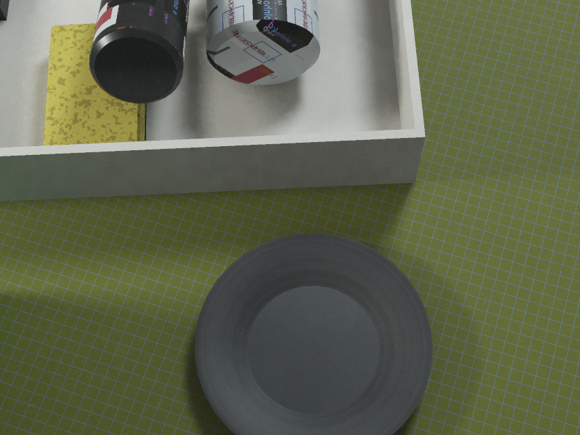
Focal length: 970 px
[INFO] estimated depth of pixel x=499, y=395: 690 millimetres
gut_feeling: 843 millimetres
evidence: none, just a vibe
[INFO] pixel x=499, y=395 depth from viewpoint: 690 millimetres
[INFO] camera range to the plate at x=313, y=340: 704 millimetres
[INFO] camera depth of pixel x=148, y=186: 745 millimetres
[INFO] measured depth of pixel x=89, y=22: 819 millimetres
